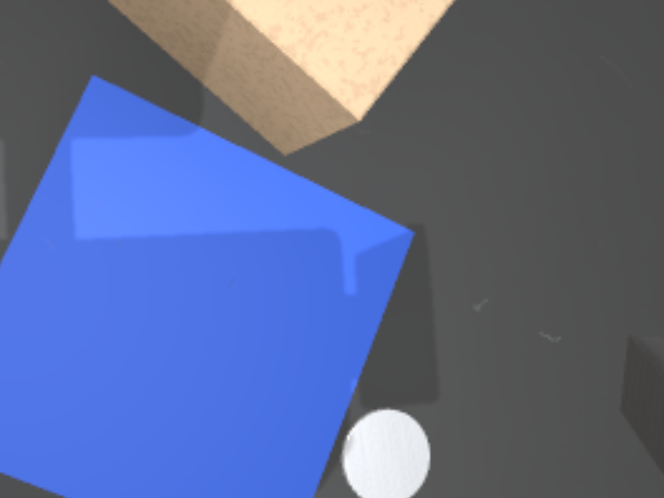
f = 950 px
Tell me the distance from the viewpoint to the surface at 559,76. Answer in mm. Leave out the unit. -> 292
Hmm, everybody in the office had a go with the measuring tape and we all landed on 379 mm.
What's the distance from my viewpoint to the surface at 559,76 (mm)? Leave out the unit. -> 379
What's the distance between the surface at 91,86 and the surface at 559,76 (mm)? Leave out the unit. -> 185
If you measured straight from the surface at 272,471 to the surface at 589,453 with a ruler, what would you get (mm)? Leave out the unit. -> 128
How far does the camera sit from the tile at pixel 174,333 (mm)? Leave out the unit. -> 315
